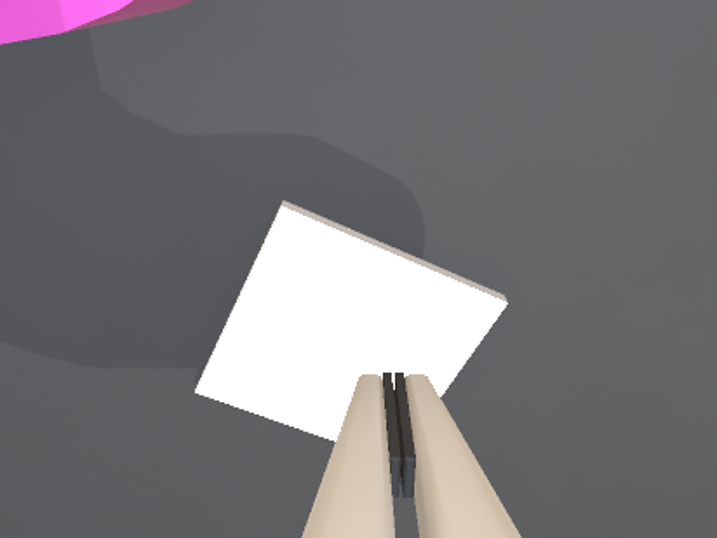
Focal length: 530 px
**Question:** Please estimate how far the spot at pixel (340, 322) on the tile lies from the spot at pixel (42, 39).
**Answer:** 95 mm

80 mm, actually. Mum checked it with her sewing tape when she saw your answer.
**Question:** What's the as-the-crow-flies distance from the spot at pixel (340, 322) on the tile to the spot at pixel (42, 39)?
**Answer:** 80 mm

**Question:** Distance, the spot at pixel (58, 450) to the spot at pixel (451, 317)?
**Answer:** 107 mm

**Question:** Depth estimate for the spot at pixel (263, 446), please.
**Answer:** 143 mm

